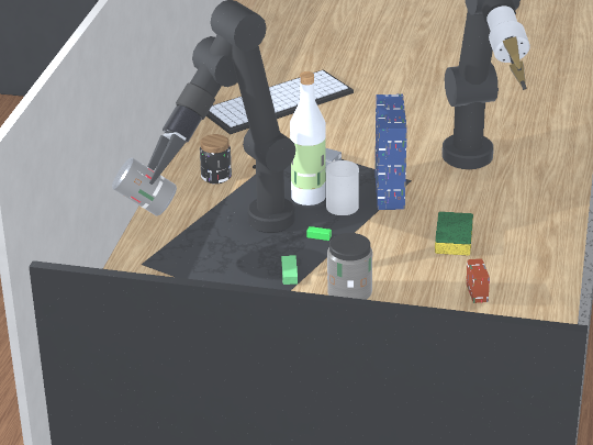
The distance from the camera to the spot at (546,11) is 4.27 m.
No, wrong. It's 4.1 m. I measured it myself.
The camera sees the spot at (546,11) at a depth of 4.1 m.
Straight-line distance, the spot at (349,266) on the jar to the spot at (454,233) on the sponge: 0.3 m.
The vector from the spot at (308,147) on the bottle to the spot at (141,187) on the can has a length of 0.42 m.
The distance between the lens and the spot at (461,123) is 3.4 m.
